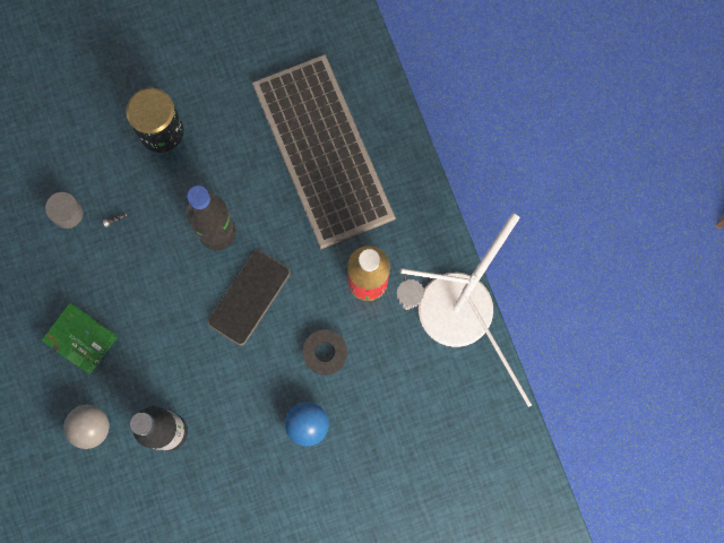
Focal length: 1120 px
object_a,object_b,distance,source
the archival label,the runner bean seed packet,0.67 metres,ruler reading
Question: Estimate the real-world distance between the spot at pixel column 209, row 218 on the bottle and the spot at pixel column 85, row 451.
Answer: 0.42 metres

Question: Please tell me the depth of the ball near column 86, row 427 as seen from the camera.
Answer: 1.68 metres

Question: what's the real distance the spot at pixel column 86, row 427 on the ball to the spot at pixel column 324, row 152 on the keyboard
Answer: 0.57 metres

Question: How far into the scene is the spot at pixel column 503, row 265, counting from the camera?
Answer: 2.75 metres

